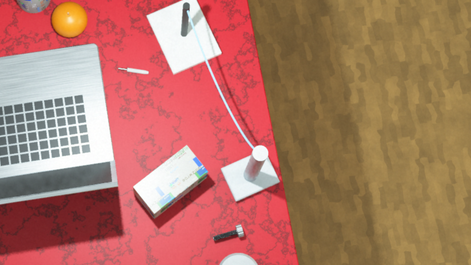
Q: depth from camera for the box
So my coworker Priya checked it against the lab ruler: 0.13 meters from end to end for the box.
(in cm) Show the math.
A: True span = 13.0 cm (from the question)
Edge pixels: (142, 203), (198, 159)
Span in the image = √((198 − 142)² + (203 − 159)²) = 71 px
Focal length ≈ 1200 px
Distance from the camera = focal length × true span / span in the image = 1200 × 13.0 / 71 = 219.7 cm
